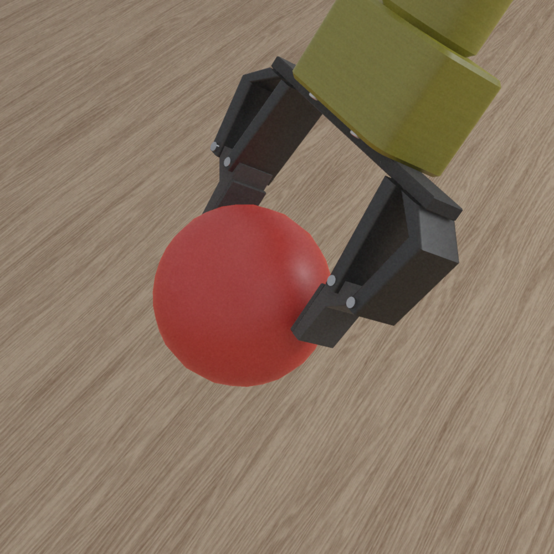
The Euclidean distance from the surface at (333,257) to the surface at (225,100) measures 0.41 m.
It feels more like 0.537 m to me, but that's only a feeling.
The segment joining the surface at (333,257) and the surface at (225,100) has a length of 0.41 m.
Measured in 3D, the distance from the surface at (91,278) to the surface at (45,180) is 0.225 m.
